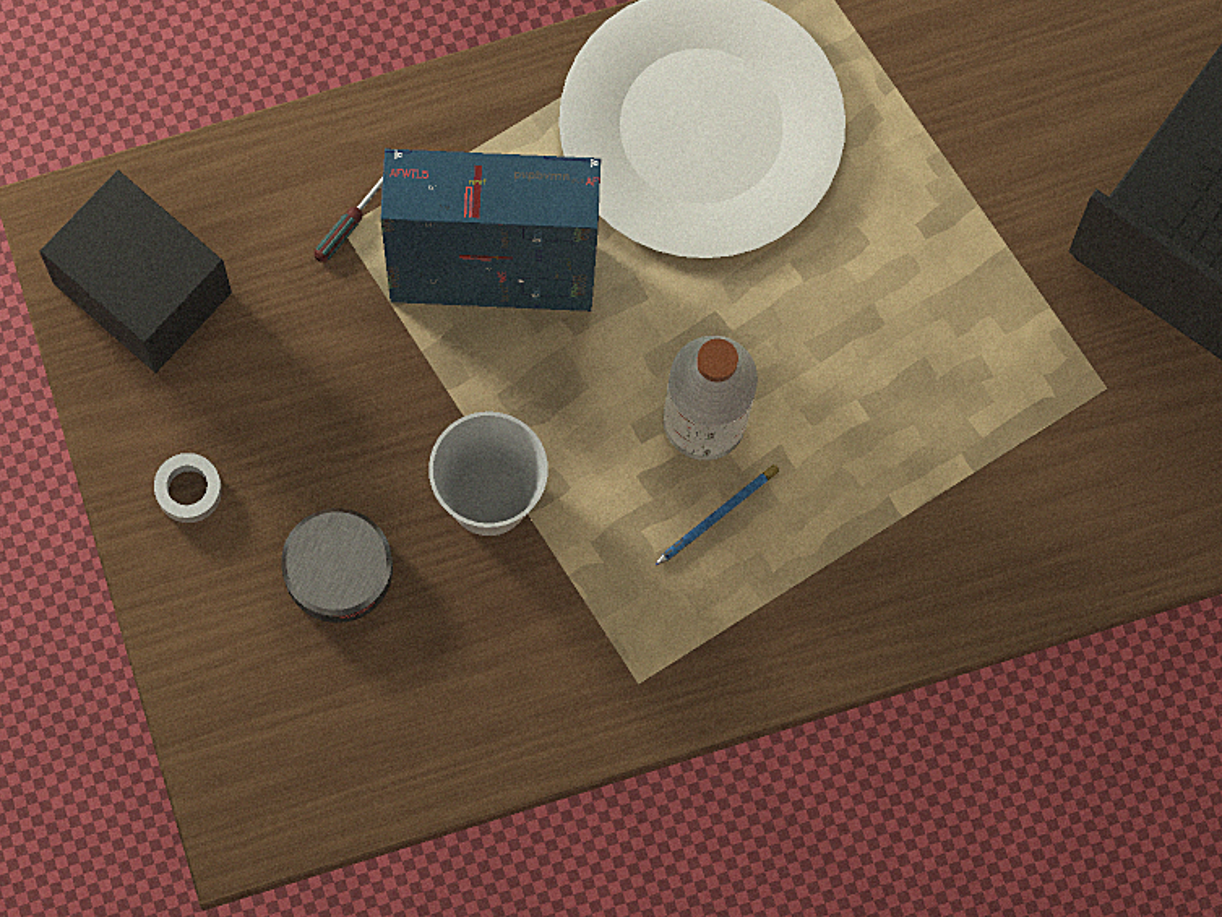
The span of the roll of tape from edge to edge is 0.05 m.
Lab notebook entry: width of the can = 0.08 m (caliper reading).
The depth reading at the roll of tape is 2.58 m.
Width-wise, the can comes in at 0.08 m.
